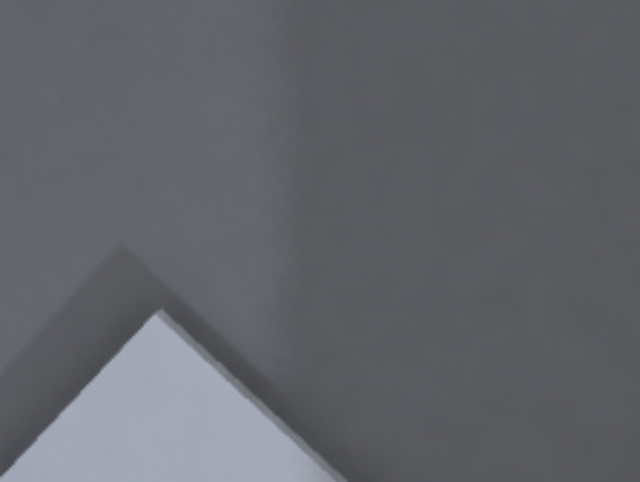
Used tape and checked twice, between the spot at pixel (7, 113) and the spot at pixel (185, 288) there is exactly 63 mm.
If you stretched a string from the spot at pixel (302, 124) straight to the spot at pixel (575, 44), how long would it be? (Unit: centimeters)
7.1 centimetres
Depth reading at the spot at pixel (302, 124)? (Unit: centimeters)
28.1 centimetres
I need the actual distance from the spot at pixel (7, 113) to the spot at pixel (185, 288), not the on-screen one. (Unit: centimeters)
6.3 centimetres
